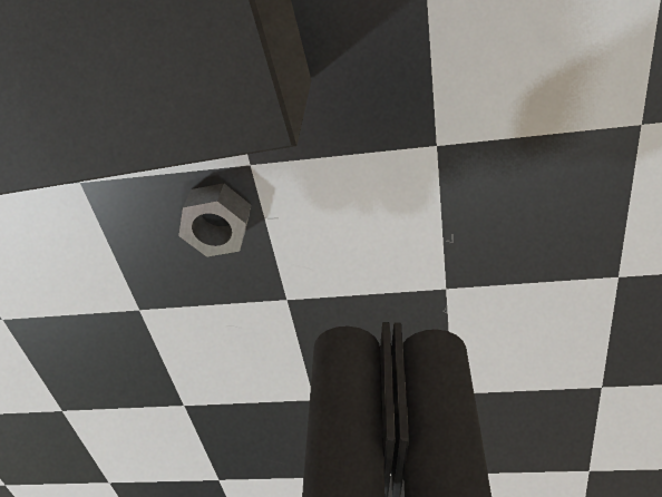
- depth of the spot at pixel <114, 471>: 10 in
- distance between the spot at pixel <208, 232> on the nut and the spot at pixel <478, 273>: 2.9 in
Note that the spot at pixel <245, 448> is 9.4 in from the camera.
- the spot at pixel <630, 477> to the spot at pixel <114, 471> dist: 7.6 in
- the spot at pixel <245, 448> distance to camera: 9.4 in
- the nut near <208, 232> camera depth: 6.8 in
